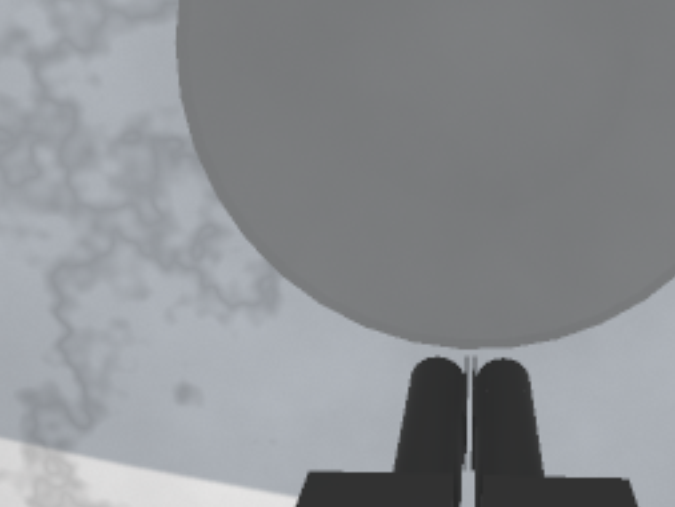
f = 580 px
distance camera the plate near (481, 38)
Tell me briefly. That's 150 mm.
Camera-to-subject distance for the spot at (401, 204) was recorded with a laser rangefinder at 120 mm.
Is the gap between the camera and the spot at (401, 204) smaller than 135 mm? yep
